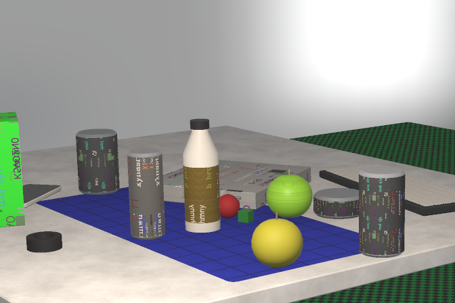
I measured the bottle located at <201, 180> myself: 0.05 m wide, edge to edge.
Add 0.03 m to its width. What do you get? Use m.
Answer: 0.08
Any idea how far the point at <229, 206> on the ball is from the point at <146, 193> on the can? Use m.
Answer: 0.16
